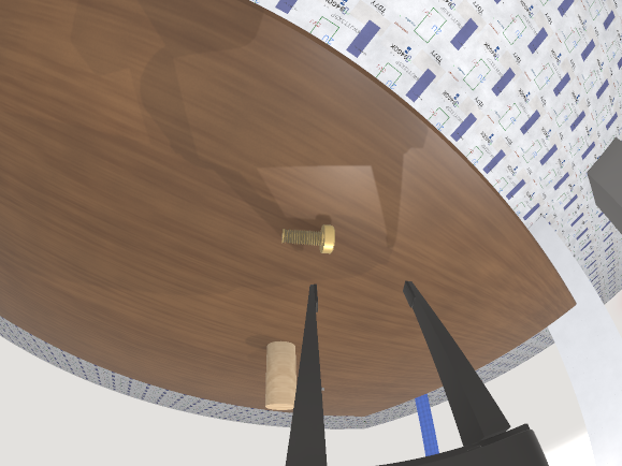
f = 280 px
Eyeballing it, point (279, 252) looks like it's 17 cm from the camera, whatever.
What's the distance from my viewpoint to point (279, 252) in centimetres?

16.7 cm.

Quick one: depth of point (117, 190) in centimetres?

12.9 cm.

